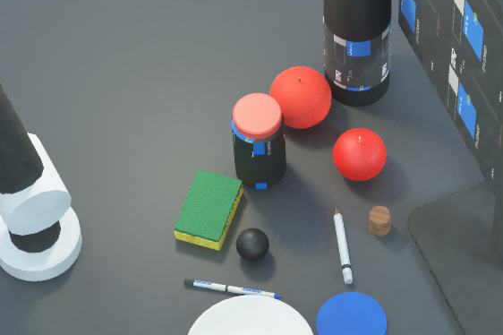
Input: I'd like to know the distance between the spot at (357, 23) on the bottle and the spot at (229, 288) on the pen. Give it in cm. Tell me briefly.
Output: roughly 37 centimetres
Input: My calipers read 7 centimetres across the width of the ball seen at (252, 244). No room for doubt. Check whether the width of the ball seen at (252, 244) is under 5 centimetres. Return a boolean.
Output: false
